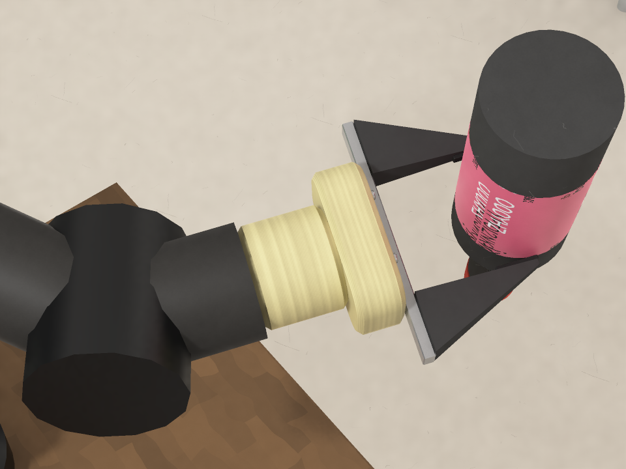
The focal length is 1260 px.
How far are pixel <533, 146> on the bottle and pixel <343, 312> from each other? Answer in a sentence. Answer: It comes to 58.3 inches.
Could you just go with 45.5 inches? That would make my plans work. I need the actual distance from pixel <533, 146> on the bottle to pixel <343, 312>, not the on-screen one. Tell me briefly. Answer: Estimated: 58.3 inches.
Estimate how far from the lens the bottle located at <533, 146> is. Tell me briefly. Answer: Maybe 20.1 inches.
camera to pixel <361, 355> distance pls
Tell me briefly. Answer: 76.1 inches, roughly.
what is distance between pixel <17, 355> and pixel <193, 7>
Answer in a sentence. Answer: That's roughly 62.8 inches.
